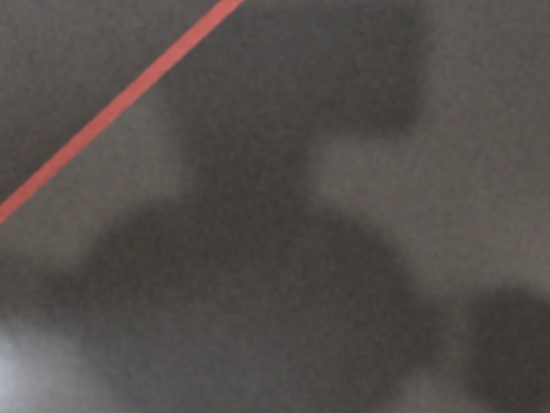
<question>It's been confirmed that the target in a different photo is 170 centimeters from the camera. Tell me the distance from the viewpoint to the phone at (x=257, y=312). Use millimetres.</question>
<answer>102 millimeters from the camera.</answer>
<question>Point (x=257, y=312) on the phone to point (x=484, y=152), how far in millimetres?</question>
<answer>About 34 millimeters apart.</answer>
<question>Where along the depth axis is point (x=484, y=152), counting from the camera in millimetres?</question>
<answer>Depth: 98 millimeters.</answer>
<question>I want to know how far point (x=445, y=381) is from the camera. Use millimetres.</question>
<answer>Around 103 millimeters.</answer>
